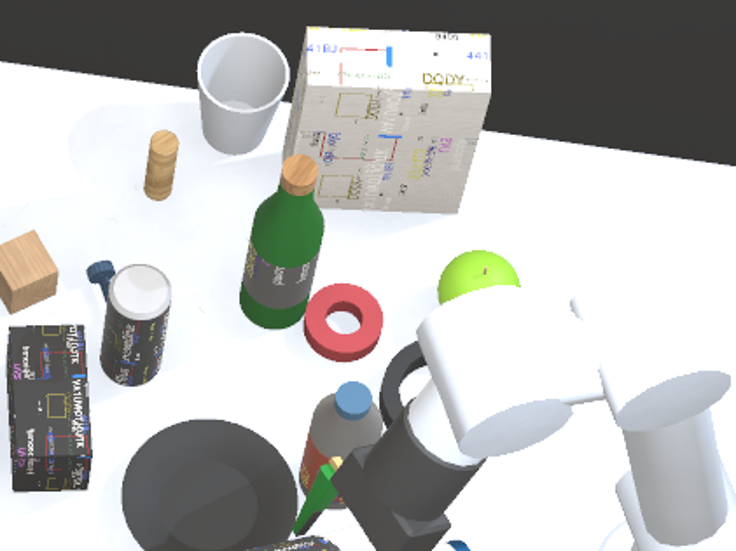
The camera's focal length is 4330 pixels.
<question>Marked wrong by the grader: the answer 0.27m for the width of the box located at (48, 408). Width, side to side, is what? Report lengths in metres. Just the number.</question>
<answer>0.07</answer>
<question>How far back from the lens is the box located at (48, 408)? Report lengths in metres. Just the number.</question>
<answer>3.63</answer>
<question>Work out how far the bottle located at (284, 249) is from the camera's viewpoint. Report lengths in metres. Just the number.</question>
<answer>3.62</answer>
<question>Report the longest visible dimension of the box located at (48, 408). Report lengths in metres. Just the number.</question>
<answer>0.14</answer>
